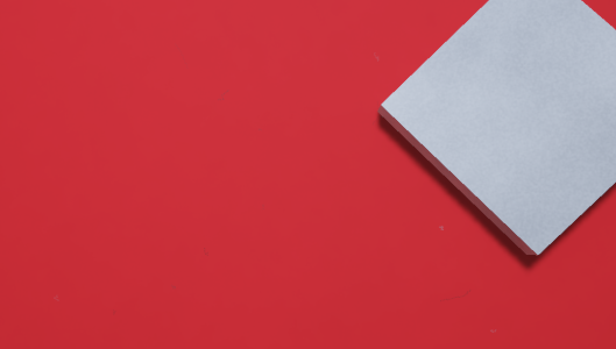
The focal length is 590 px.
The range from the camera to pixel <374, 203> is 166 millimeters.
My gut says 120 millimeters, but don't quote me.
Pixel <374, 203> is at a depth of 166 millimeters.
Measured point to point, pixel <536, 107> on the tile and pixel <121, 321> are 126 millimeters apart.
